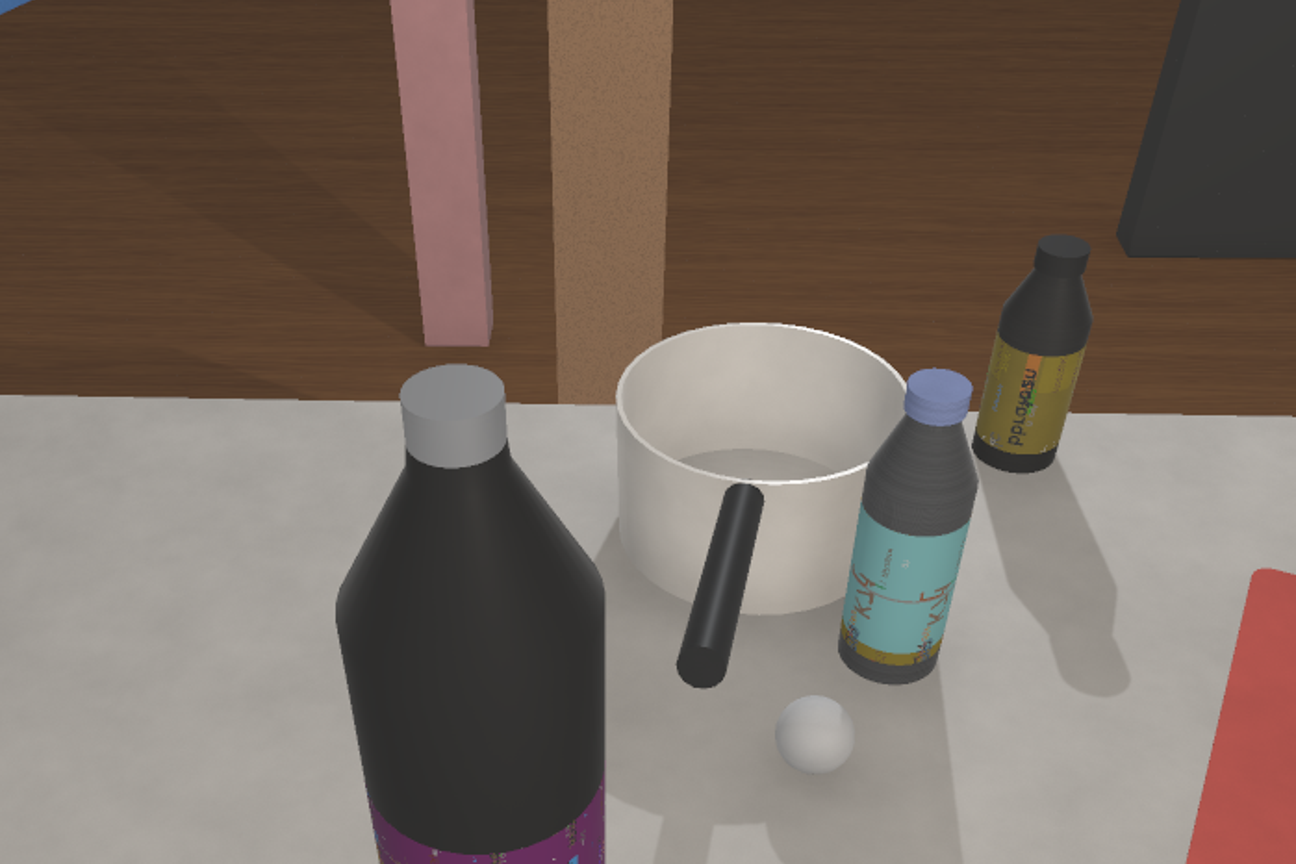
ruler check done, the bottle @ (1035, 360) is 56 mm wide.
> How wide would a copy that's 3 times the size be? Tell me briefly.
Going by the figure you gave, it's 168 mm.
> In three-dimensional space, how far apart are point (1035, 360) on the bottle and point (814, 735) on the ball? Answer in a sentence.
The vector from point (1035, 360) on the bottle to point (814, 735) on the ball has a length of 339 mm.
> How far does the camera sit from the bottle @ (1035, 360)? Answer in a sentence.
The distance between the lens and the bottle @ (1035, 360) is 877 mm.
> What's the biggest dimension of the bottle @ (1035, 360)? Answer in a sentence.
The overall length of the bottle @ (1035, 360) works out to 161 mm.
